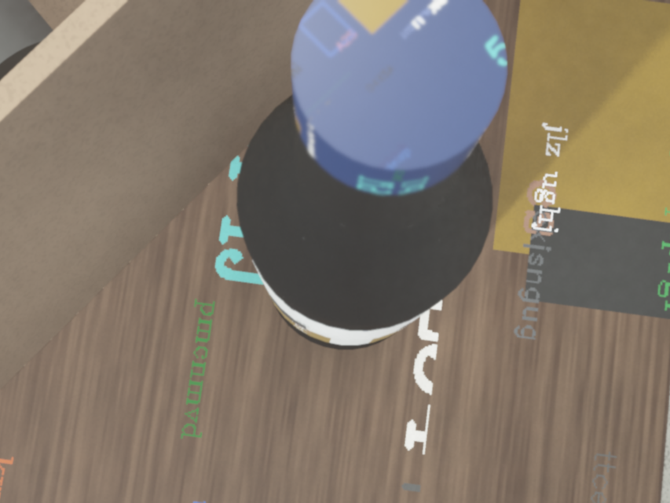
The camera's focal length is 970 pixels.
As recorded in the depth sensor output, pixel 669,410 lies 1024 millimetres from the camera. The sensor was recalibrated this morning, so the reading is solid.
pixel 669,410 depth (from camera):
1024 millimetres
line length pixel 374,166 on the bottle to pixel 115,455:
251 millimetres
